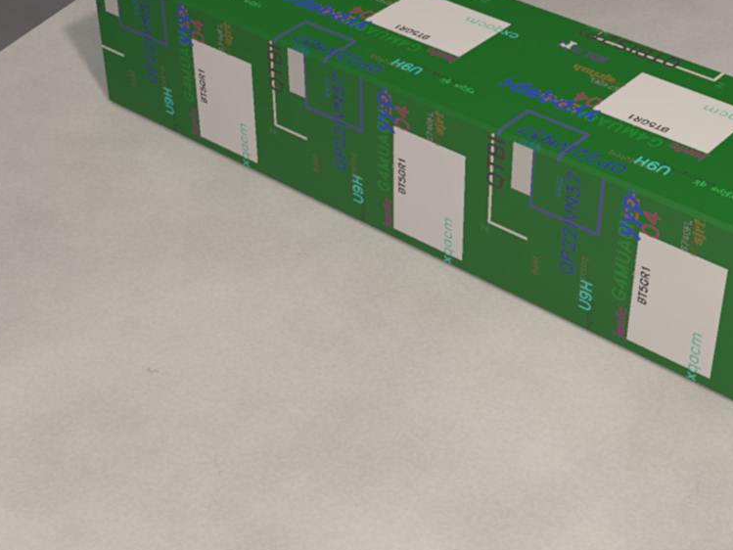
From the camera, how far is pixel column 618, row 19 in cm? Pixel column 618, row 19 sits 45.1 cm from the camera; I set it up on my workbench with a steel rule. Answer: 45.1
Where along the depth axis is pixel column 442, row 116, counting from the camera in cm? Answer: 33
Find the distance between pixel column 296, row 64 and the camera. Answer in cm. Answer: 35.5
